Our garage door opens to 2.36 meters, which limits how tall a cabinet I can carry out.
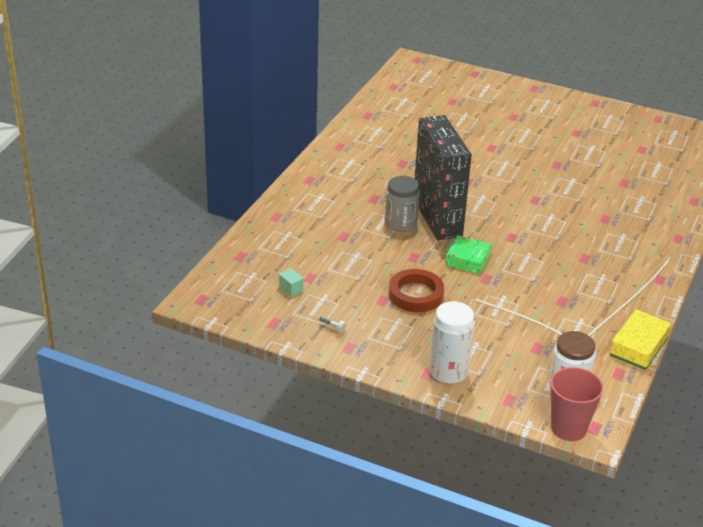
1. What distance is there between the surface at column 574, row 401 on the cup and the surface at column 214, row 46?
1.95 meters
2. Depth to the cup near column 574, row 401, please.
2.17 meters
